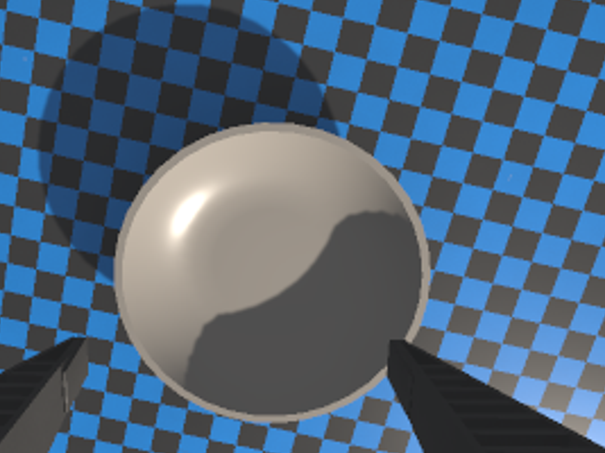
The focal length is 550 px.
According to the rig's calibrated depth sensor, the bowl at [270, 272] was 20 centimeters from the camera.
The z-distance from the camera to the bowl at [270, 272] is 20 centimeters.
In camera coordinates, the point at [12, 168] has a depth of 18.7 centimeters.
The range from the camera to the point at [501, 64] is 19.2 centimeters.
